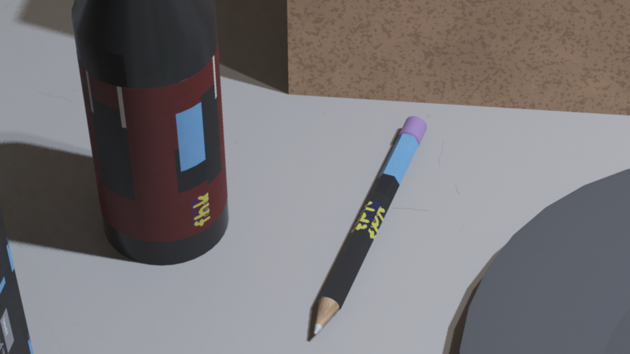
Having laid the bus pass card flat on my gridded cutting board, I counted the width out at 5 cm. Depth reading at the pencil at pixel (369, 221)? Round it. Somewhere near 62 cm.
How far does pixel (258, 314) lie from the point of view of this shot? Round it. The depth is 59 cm.
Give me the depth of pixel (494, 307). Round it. About 58 cm from the camera.
